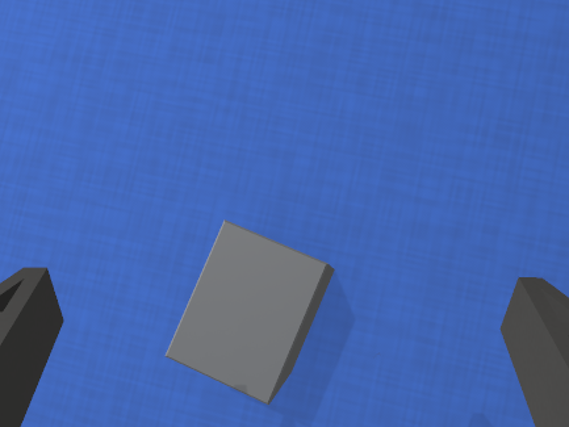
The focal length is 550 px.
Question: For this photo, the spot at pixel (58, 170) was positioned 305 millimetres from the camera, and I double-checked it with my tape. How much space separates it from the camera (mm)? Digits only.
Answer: 305

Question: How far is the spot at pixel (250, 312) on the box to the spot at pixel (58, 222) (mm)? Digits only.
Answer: 150

